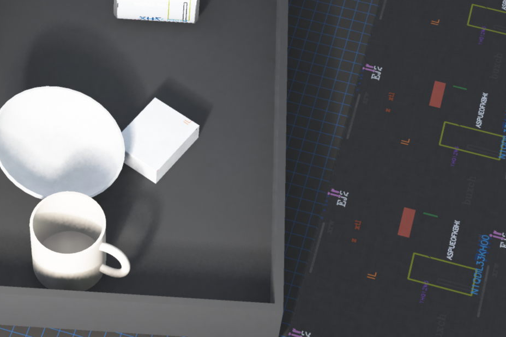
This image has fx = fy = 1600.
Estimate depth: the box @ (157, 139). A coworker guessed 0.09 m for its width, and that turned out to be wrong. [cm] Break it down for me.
True size ~ 9.3 cm
Edge pixels: (130, 166), (179, 113)
Apparent size = sqrt((179 - 130)**2 + (166 - 113)**2) = 72 px
Distance from the camera = focal length * true size / apparent size = 1600 * 9.3 / 72 = 206.7 cm
